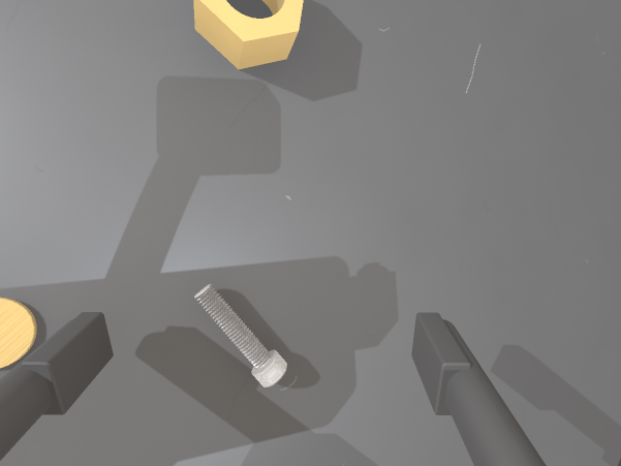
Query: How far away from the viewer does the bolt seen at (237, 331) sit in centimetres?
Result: That's 12.8 cm.
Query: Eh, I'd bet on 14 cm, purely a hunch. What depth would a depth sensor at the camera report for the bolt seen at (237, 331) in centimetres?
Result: The bolt seen at (237, 331) sits about 12.8 cm away.
